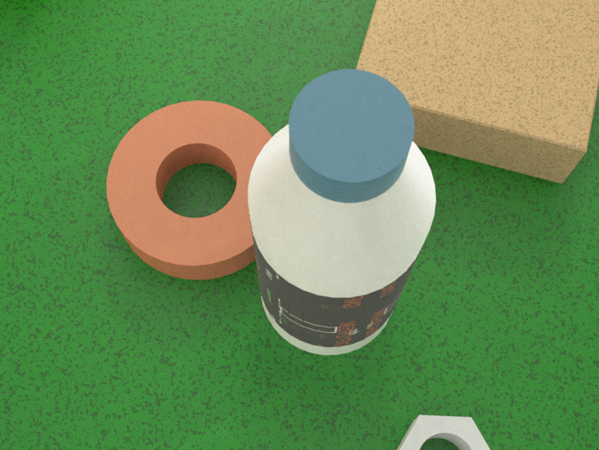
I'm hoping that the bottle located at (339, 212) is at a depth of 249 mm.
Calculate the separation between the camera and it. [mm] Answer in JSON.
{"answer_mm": 209}
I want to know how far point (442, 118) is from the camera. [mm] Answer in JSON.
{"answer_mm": 323}
